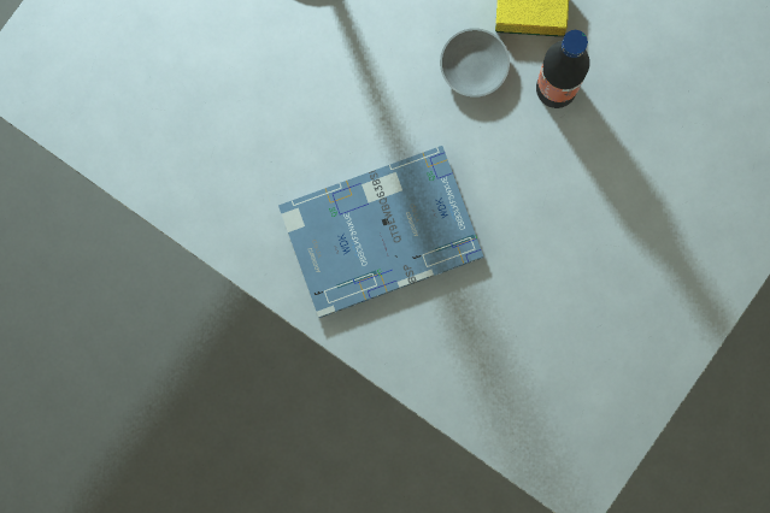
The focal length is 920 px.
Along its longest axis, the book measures 0.248 metres.
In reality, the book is 0.169 metres wide.
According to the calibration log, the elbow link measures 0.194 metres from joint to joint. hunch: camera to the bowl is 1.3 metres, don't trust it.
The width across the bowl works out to 0.097 metres.
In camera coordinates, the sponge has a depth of 1.304 metres.
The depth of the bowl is 1.337 metres.
